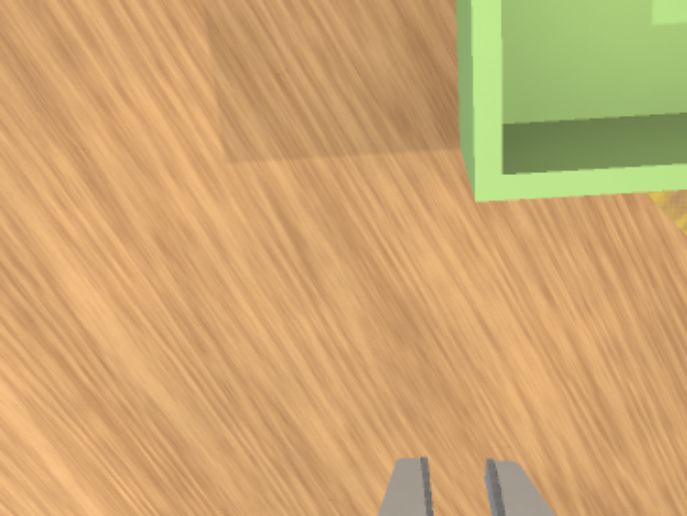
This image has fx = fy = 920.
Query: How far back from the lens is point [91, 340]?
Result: 31.3cm
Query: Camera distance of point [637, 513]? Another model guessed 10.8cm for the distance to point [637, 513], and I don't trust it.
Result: 33.8cm
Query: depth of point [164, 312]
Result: 30.8cm
